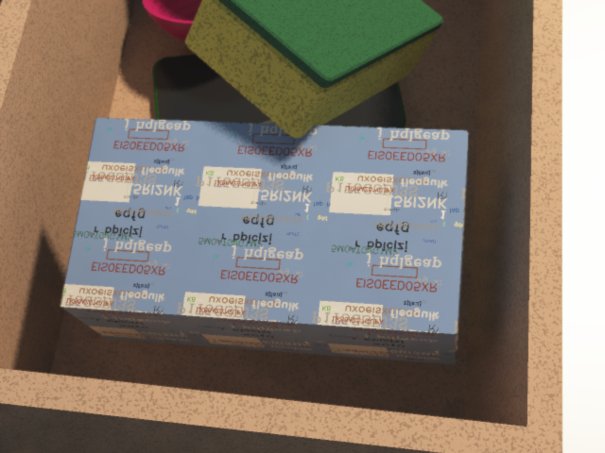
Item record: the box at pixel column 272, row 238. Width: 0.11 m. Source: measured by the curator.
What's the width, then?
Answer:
0.11 m
